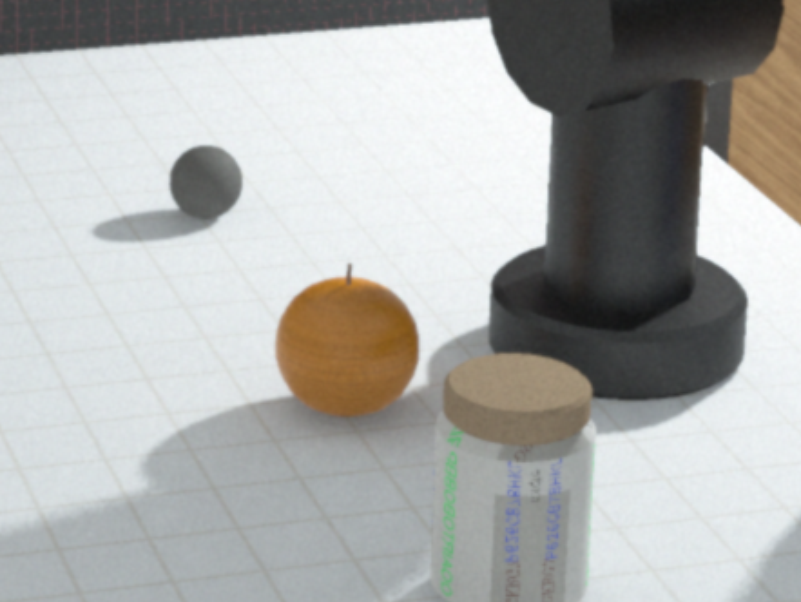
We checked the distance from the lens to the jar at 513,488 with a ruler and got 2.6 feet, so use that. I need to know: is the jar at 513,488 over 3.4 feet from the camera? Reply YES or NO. NO
